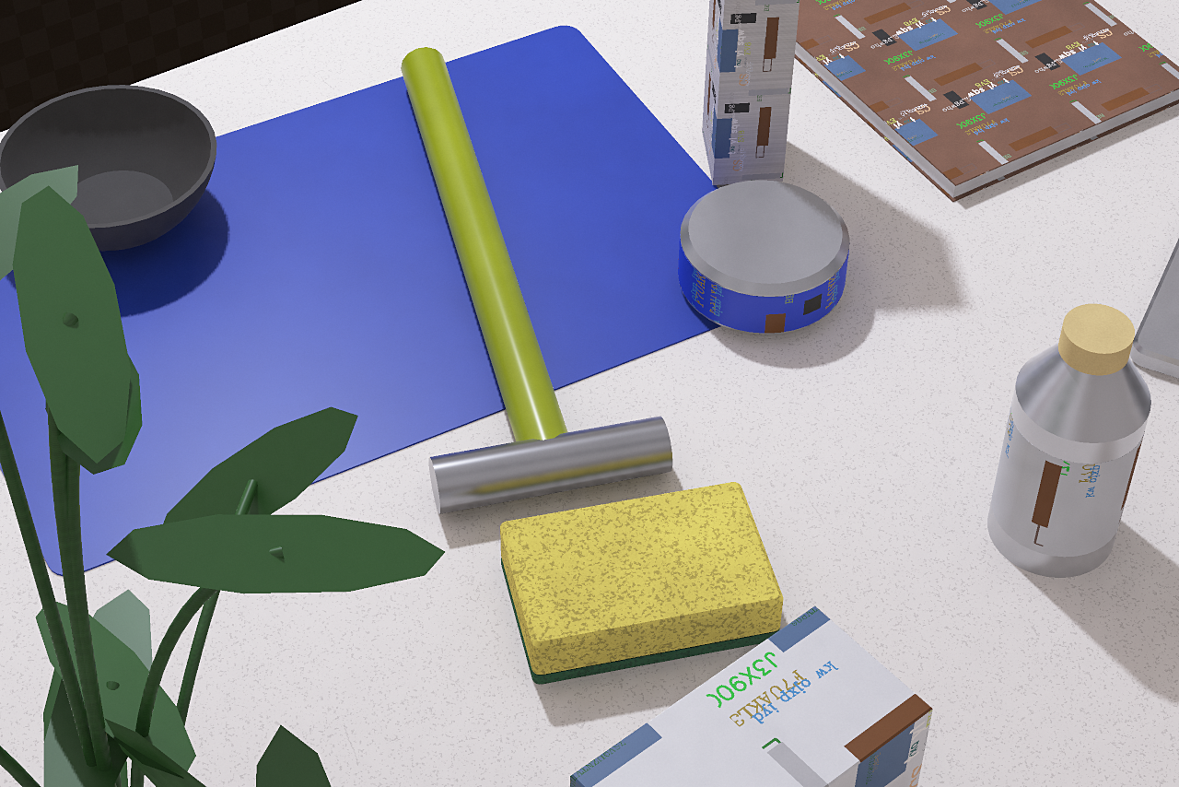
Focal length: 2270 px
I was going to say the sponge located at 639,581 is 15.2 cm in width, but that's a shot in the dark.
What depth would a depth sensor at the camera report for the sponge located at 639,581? 98.7 cm
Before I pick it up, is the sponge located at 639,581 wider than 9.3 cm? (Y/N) N
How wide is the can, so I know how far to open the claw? 8.3 cm
